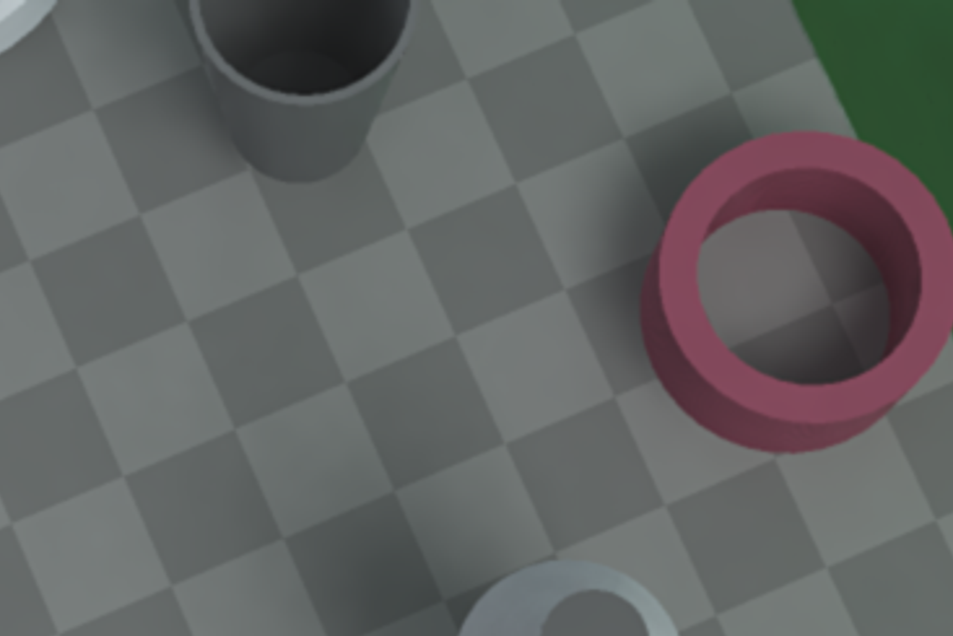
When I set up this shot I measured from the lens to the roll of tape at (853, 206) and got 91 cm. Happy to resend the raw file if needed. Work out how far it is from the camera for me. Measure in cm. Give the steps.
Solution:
Distance = 91.0 cm (given)
No estimate is needed, so the answer is 91.0 cm.
